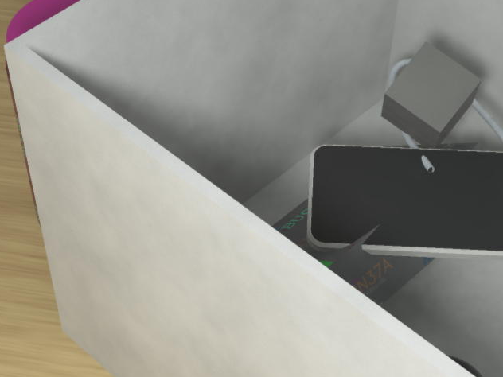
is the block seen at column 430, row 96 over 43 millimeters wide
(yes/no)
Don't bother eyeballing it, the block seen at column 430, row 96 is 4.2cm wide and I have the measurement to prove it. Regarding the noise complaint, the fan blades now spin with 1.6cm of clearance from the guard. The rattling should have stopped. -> no
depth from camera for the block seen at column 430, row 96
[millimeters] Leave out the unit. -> 599
